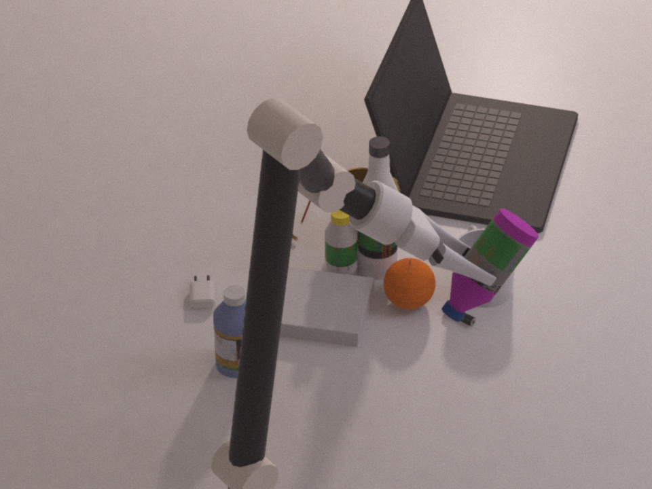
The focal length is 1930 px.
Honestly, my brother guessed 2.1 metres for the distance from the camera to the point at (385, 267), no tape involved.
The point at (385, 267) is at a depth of 2.88 metres.
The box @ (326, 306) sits 2.8 metres from the camera.
